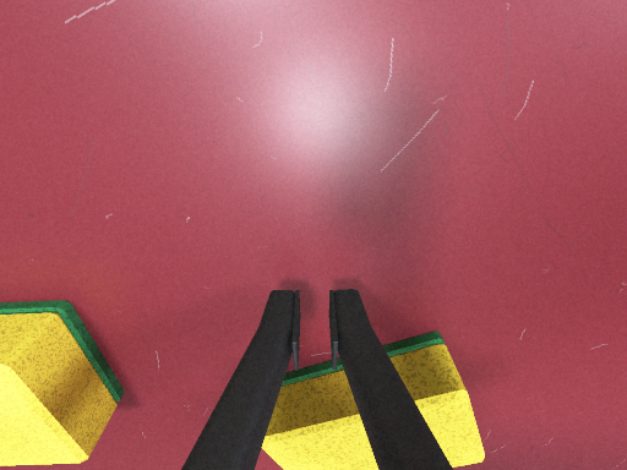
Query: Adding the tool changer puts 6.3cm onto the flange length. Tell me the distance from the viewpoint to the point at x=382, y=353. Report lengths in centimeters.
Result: Roughly 8.6 cm
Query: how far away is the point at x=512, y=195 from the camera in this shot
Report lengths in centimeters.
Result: Roughly 10.3 cm
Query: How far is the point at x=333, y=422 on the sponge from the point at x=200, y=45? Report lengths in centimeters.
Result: Roughly 13.6 cm
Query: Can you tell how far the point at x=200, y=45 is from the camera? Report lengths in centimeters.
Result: Roughly 8.1 cm
